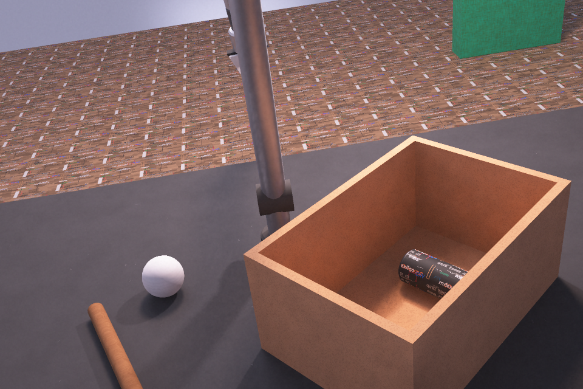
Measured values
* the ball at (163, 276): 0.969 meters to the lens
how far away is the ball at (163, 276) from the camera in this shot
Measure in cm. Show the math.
Depth = 96.9 cm (your figure)
There's nothing to calculate: the depth is 96.9 cm.
